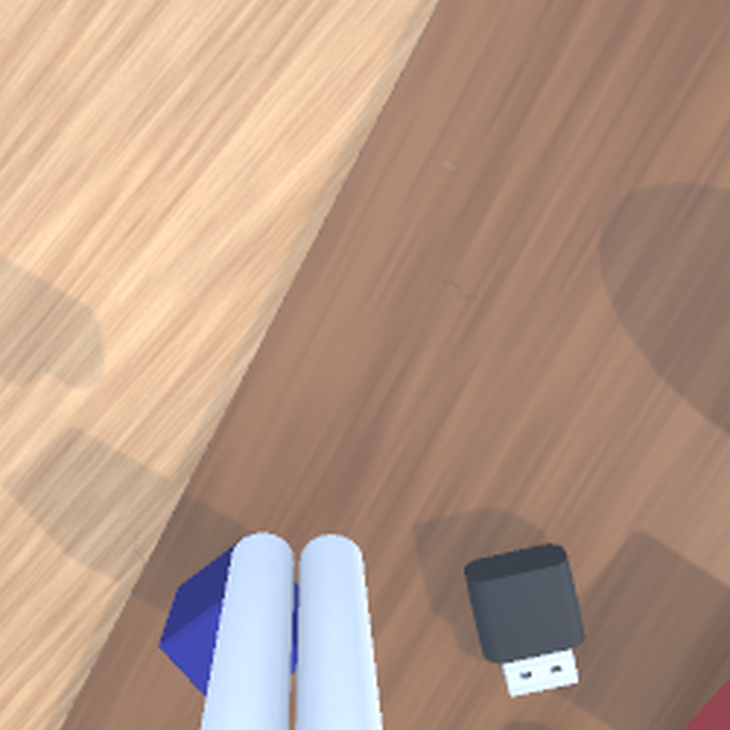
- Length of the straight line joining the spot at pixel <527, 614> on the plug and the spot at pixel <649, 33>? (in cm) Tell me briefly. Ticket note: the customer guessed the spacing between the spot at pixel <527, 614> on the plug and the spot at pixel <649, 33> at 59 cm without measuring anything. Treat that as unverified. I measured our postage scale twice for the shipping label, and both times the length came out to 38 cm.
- Somewhere around 11.2 cm.
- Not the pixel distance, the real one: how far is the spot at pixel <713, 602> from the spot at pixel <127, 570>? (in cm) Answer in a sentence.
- I get 12.2 cm.
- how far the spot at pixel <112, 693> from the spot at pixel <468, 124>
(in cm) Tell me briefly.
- Approximately 13.9 cm.
